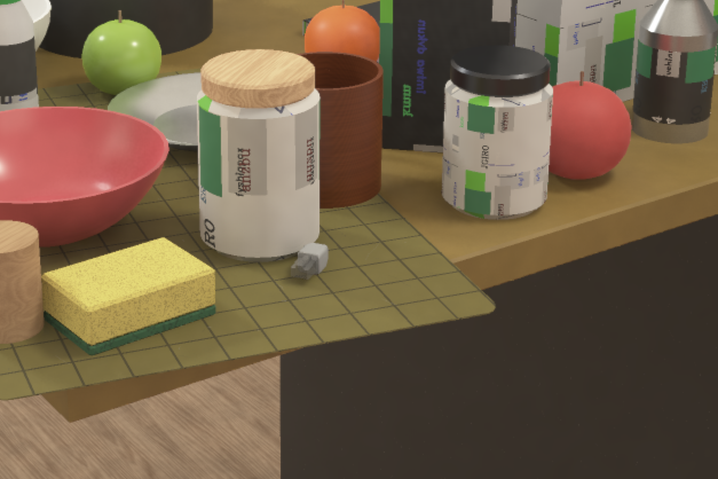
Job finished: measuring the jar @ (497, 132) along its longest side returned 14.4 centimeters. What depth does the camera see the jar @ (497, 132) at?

about 134.9 centimeters

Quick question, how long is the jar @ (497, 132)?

14.4 centimeters

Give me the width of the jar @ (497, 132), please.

about 8.5 centimeters

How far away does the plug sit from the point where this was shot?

about 128.8 centimeters

